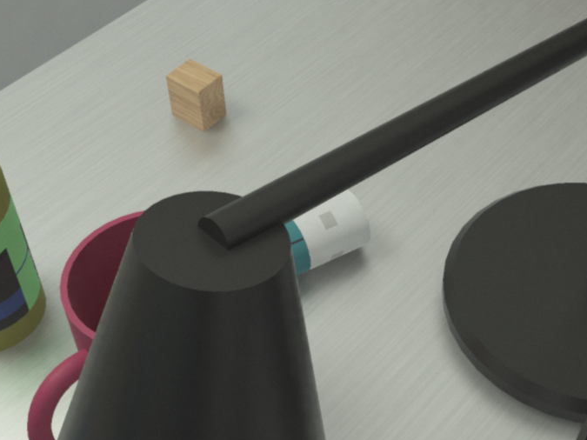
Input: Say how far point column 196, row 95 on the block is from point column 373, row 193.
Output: 4.8 inches
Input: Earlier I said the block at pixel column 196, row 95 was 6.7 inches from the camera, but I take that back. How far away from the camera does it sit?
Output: 24.6 inches
